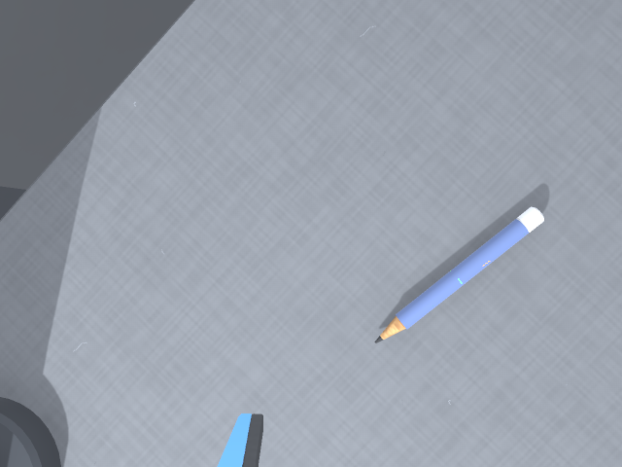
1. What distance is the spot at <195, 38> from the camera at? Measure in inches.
11.8 inches
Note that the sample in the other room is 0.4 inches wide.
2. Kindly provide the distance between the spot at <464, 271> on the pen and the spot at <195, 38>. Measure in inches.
8.1 inches
